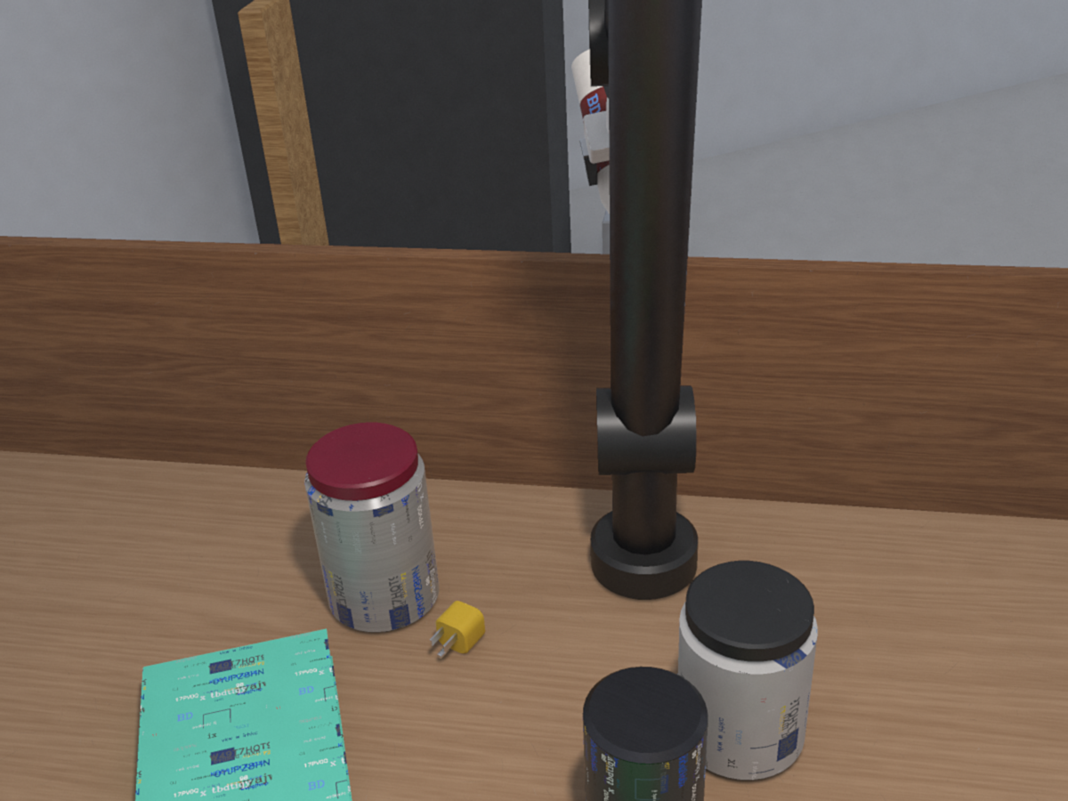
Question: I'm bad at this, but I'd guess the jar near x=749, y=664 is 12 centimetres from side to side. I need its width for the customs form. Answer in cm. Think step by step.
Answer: Distance ~ 72.3 cm
Edges: (679, 668), (812, 672)
Apparent span = sqrt((812 - 679)**2 + (672 - 668)**2) = 133 px
Focal length ~ 1130 px
True span = distance * apparent span / focal length = 72.3 * 133 / 1130 = 8.5 cm
